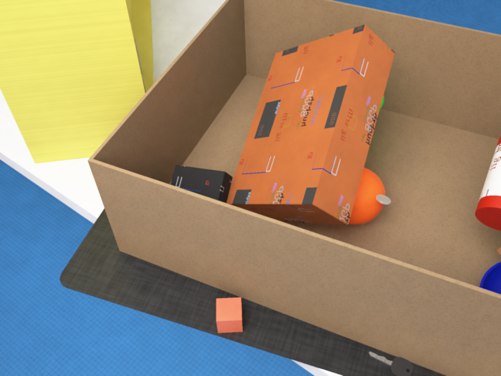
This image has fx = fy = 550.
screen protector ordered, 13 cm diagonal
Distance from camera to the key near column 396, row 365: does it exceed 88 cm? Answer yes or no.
No.

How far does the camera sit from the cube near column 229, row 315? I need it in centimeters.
It's roughly 62 cm from the lens.

